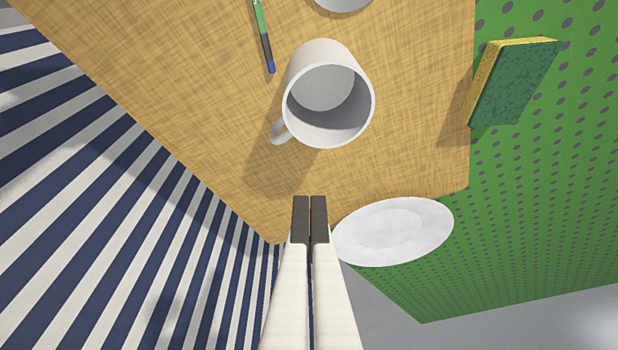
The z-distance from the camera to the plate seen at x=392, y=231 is 463 mm.
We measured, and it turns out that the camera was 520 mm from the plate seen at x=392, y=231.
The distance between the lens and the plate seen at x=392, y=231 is 520 mm.
